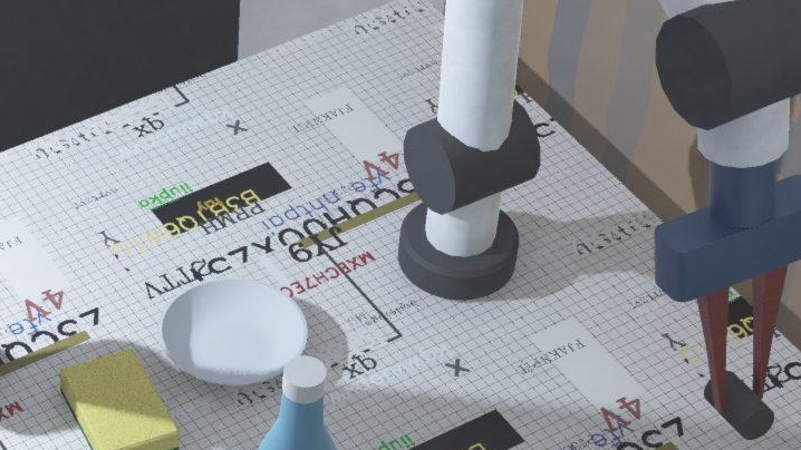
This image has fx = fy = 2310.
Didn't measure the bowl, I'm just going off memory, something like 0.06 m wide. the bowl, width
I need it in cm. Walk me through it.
Depth: about 192.8 cm
Opposite edges: (158, 331), (307, 331)
Size in pixels = 307 - 158 = 149 px
Physical size = depth * size in pixels / focal length = 192.8 * 149 / 2310 = 12.4 cm
